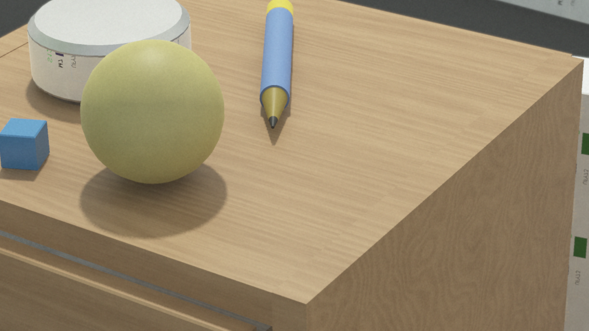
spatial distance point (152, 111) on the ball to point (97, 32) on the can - 123 mm
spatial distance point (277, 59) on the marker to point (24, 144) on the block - 149 mm
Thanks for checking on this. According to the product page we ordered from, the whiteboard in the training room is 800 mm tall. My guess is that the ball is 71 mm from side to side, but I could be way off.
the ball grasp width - 65 mm
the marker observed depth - 853 mm
